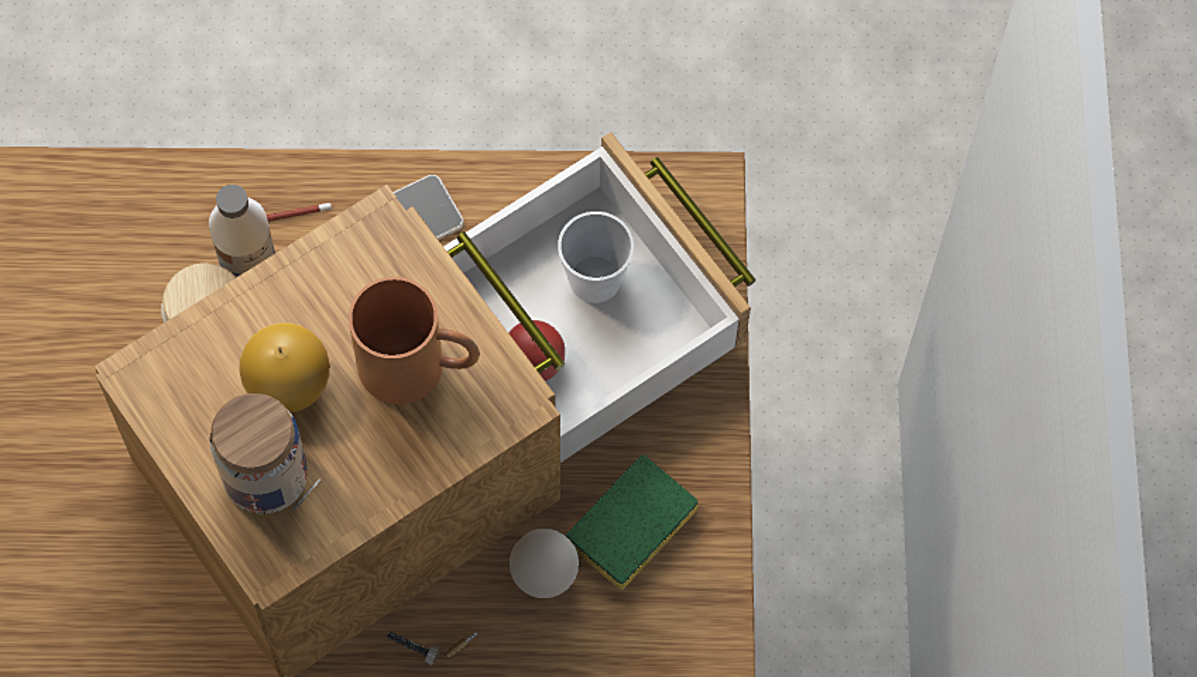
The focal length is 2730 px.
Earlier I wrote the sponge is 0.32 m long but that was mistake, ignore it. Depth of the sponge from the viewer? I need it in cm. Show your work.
True size ≈ 11.8 cm
Edges: (592, 564), (672, 478)
Size in the image = √((672 − 592)² + (564 − 478)²) = 117 px
Distance from the camera = focal length × true size ÷ size in the image = 2730 × 11.8 ÷ 117 = 275.3 cm
